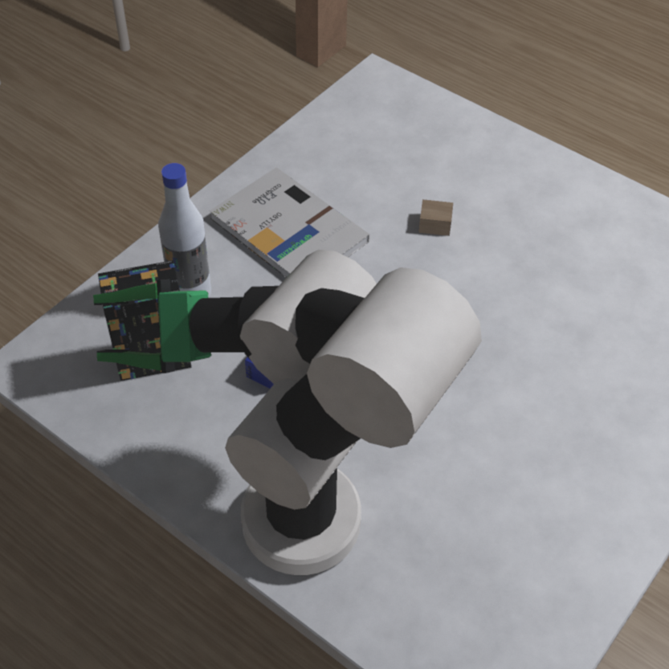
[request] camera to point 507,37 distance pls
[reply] It's roughly 318 centimeters from the lens.
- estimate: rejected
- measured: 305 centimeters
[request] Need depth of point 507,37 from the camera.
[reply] The answer is 305 centimeters.
